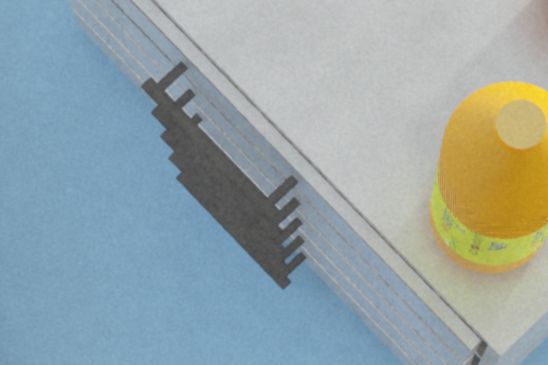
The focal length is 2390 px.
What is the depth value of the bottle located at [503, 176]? 1.45 m
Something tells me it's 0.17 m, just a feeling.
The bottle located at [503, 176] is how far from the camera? 1.45 m
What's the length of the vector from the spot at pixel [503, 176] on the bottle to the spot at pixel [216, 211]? 0.73 m
